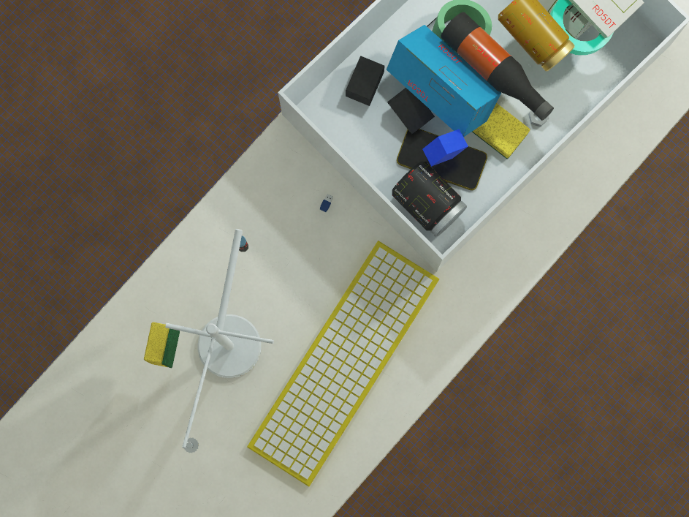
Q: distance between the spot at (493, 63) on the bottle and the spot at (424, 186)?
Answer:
0.24 m
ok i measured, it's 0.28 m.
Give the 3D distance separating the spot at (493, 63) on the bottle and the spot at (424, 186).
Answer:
0.28 m
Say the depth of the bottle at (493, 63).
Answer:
2.99 m
